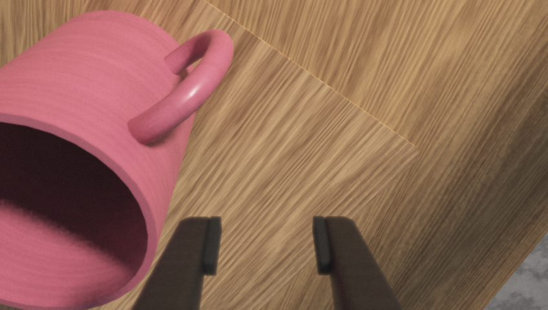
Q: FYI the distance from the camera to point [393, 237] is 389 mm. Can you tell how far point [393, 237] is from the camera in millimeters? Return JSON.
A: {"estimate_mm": 389}
